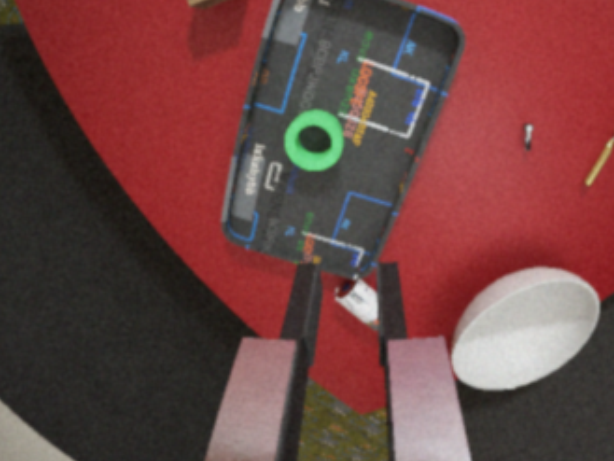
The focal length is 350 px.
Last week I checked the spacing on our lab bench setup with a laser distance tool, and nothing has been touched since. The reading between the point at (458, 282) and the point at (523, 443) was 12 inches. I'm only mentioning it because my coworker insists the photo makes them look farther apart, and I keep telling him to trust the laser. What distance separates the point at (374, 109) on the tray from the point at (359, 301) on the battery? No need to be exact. 7 inches.
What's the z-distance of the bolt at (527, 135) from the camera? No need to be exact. 10 inches.
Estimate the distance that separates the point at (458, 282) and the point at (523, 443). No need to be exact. 12 inches.
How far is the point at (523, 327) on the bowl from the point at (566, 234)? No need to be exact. 5 inches.
